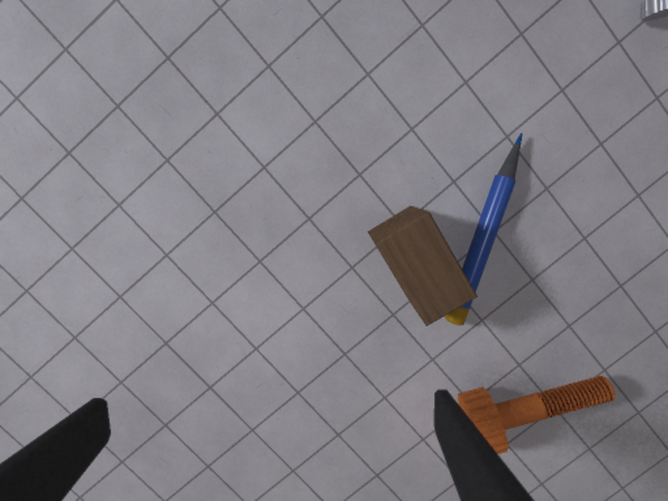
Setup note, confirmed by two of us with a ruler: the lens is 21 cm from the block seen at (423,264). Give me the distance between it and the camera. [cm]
21 centimeters

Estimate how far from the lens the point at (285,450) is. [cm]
Around 27.9 centimeters

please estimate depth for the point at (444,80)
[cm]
Around 24.2 centimeters

